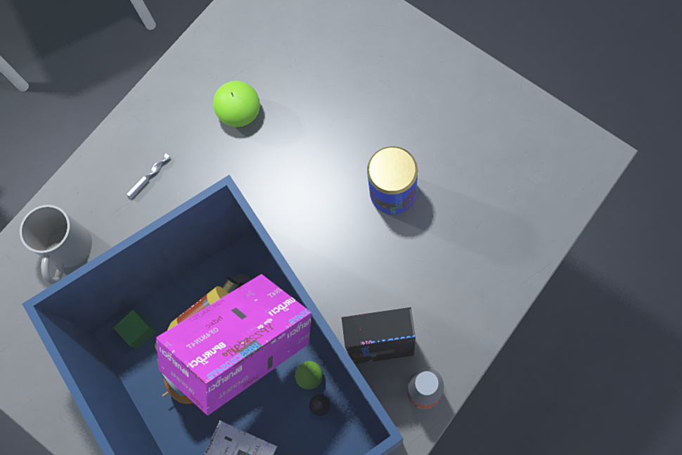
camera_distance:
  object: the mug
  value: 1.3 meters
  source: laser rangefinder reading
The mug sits 1.3 meters from the camera.
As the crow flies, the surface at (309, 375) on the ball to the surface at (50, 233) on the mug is 0.466 meters.
